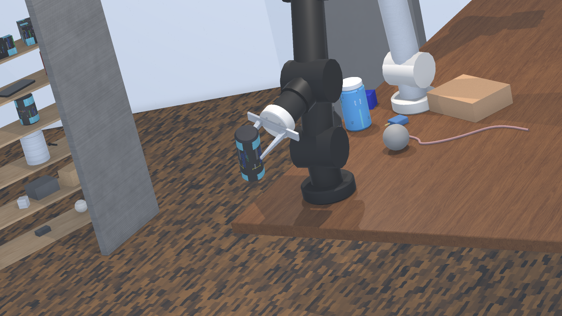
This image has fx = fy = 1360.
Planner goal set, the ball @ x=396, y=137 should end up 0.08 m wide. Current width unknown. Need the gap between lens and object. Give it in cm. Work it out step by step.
True size ≈ 6.6 cm
Endpoints: (382, 137), (409, 137)
Apparent size = 409 − 382 = 27 px
Depth = focal length × true size / apparent size = 1360 × 6.6 / 27 = 332.4 cm
